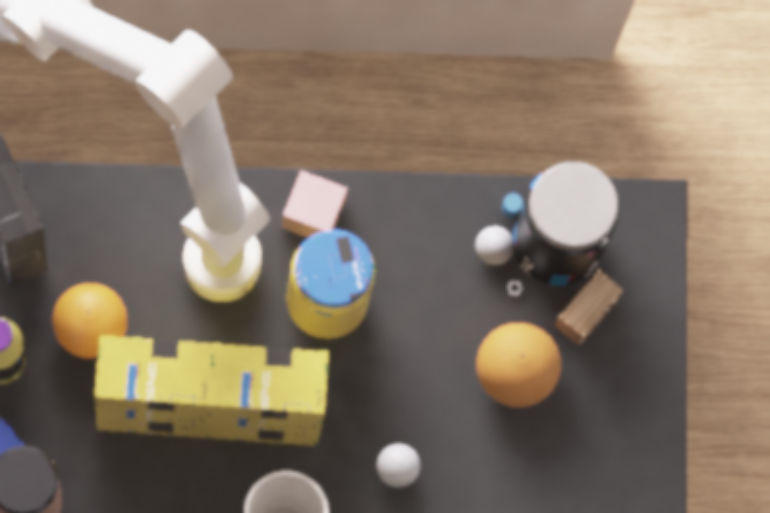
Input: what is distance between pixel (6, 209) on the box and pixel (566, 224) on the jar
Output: 51 cm
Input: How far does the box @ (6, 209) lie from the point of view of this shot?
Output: 352 cm
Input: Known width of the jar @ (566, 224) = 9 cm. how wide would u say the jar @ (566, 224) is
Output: 9 cm
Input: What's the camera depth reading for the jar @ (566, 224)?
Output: 374 cm
